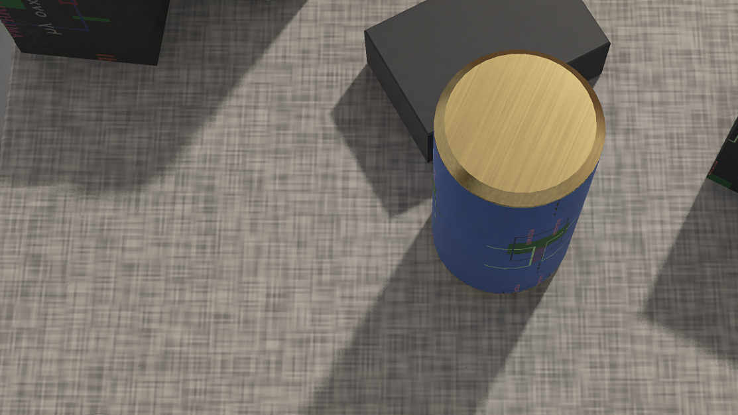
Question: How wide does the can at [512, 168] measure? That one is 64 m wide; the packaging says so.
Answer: About 64mm, going by the photo. Is 64 m a typo?

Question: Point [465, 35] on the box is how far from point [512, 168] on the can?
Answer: 139mm

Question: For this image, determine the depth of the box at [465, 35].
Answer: 560mm

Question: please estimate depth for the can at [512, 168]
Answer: 443mm

